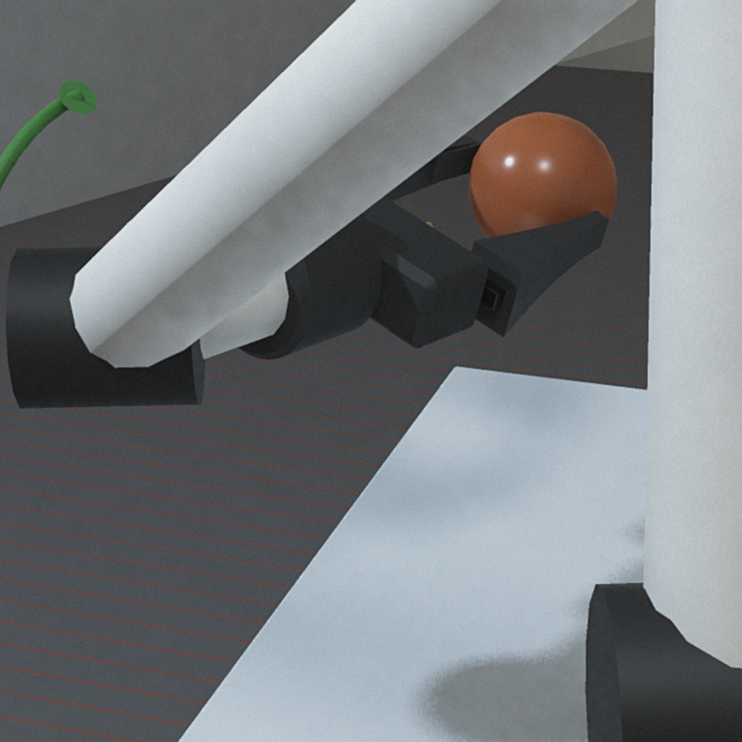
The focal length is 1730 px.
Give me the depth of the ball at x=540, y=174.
Approx. 80.1 cm
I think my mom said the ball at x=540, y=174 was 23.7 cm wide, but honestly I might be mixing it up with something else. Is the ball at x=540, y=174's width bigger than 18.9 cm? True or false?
False
